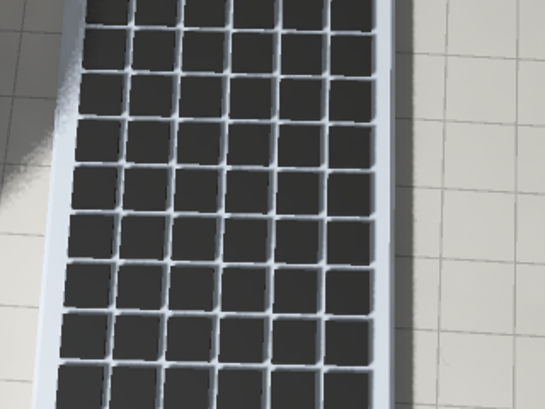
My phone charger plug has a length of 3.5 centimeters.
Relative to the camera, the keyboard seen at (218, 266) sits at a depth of 51 centimeters.
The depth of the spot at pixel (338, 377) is 49.3 centimeters.
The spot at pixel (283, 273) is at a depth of 50.6 centimeters.
